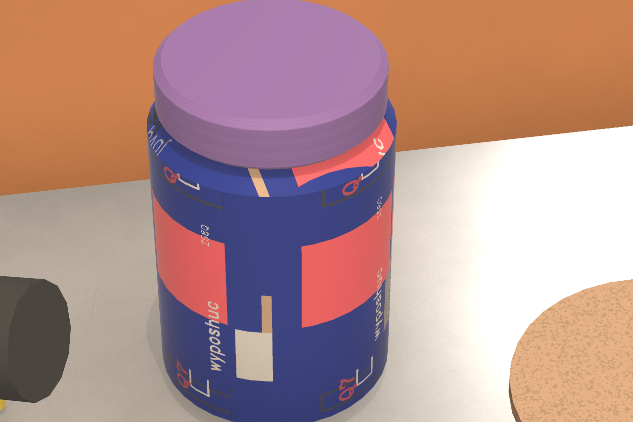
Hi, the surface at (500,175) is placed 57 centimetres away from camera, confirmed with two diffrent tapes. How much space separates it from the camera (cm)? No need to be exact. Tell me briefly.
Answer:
57 centimetres from the camera.
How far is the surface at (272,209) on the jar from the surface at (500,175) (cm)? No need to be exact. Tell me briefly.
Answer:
Straight line: 16 centimetres.
